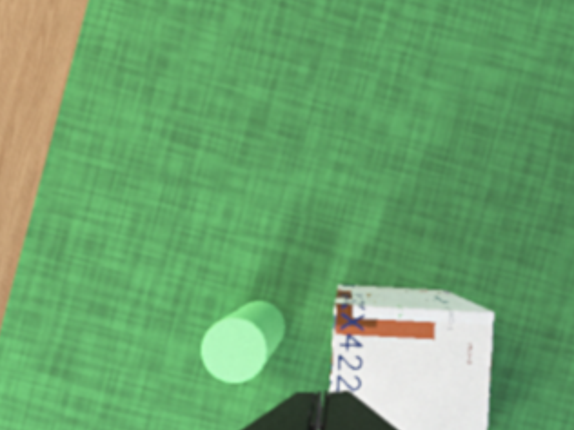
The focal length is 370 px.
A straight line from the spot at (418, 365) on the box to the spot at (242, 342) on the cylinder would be 10.5 cm long.
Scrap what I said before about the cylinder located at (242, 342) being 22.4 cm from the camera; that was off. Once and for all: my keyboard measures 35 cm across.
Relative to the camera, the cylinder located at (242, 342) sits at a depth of 22.5 cm.
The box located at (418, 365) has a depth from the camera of 17.9 cm.
